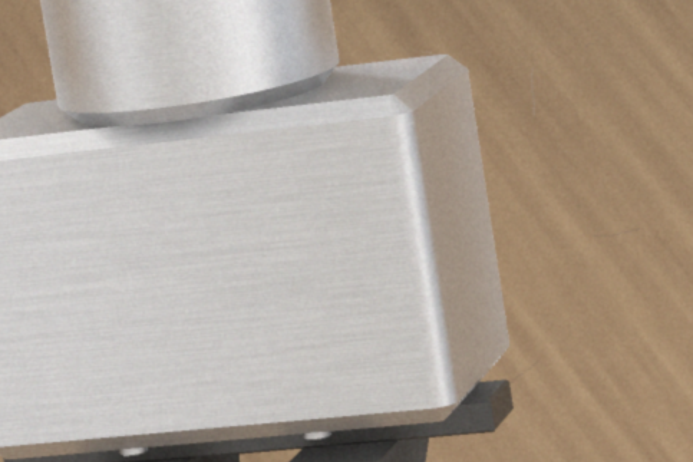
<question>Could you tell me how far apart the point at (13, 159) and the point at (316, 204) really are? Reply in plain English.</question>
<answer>approx 55mm</answer>
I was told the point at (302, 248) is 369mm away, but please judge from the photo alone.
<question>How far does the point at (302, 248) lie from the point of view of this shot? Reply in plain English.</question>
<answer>Its depth is about 680mm.</answer>
